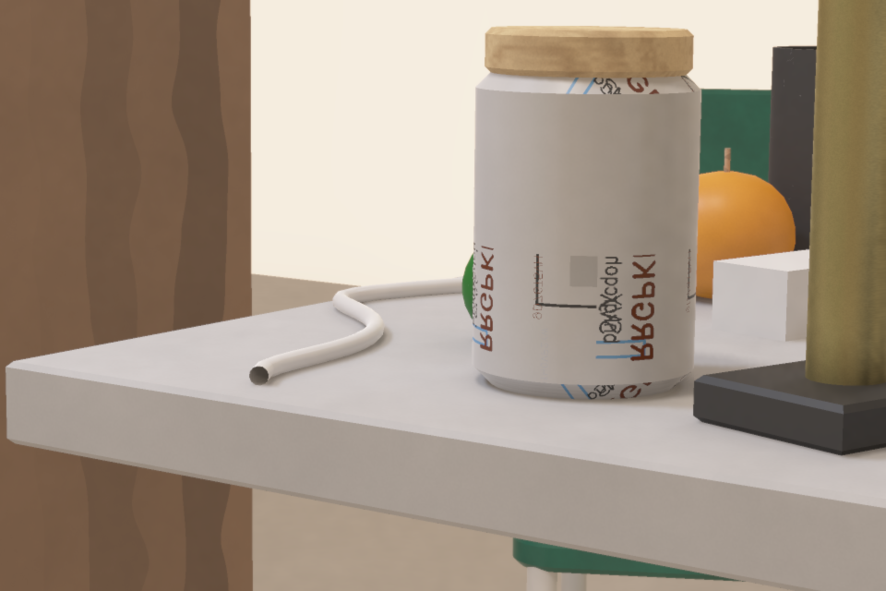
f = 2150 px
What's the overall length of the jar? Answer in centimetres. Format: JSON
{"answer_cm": 12.1}
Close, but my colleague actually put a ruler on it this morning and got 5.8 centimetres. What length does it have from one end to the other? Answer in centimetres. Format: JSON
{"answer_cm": 5.8}
